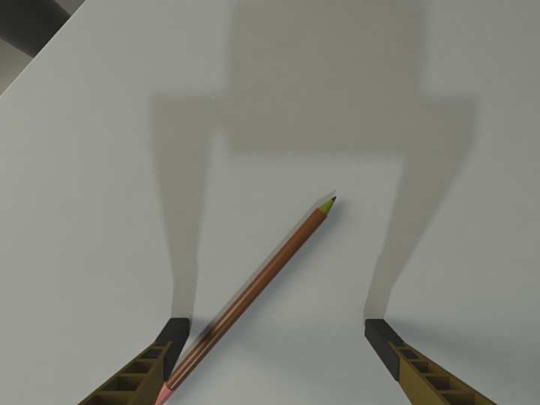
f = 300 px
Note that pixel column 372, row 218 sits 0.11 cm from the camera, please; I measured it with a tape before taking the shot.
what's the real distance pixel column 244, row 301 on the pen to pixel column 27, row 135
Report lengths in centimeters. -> 13.2 cm
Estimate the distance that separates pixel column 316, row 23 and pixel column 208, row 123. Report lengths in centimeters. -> 7.3 cm
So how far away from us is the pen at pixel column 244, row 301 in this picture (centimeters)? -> 14.9 cm
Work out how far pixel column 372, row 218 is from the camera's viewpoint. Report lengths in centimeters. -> That 0.11 cm doesn't fit this picture. I'd estimate 15.8 cm.
